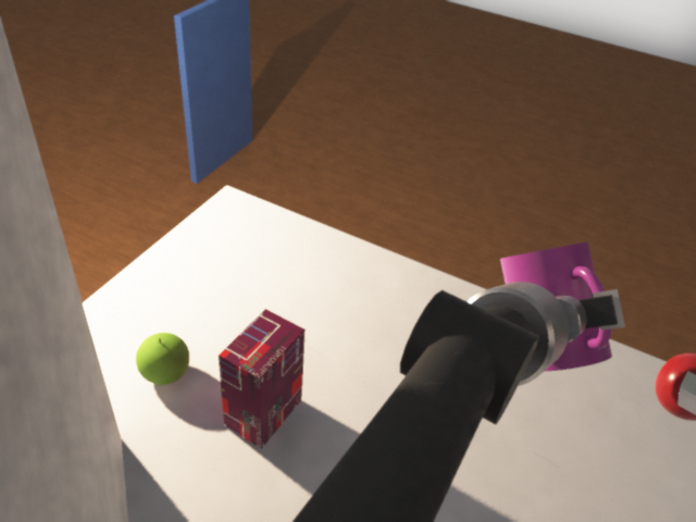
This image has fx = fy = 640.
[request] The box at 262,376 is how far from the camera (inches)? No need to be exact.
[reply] Estimated at 30 inches.
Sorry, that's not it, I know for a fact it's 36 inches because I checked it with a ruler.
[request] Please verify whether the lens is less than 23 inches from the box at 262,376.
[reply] nope
